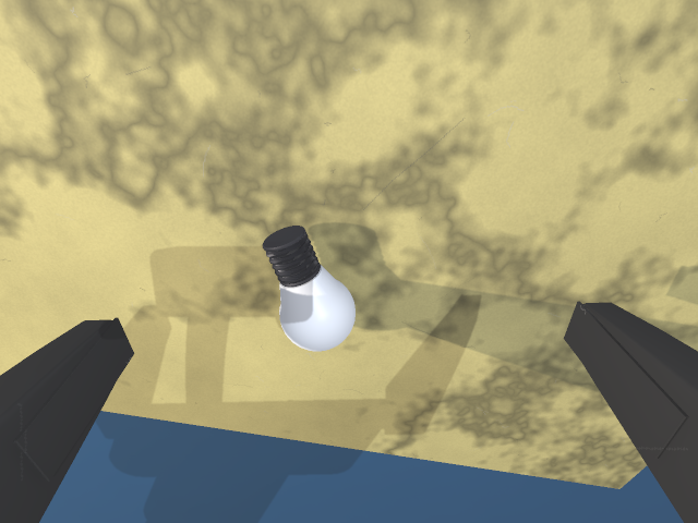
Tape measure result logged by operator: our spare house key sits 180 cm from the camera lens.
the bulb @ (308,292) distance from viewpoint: 10.7 cm
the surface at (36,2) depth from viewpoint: 8.9 cm
